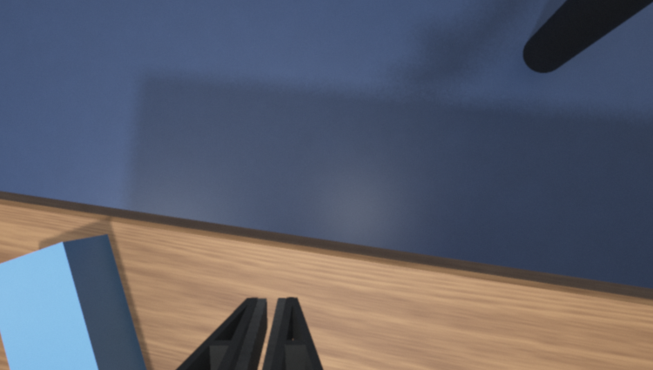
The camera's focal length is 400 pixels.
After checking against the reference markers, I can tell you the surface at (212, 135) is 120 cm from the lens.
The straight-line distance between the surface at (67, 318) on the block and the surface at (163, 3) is 126.4 cm.
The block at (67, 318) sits 19 cm from the camera.
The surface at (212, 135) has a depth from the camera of 120 cm.
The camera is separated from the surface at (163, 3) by 122.5 cm.
